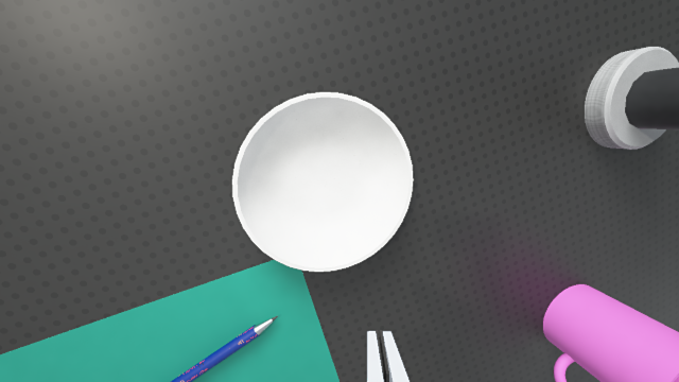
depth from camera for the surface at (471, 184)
Around 10.6 inches

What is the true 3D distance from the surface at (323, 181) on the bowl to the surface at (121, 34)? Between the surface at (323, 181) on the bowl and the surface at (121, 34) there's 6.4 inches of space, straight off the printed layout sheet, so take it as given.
6.4 inches

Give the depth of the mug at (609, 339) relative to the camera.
Around 10.7 inches

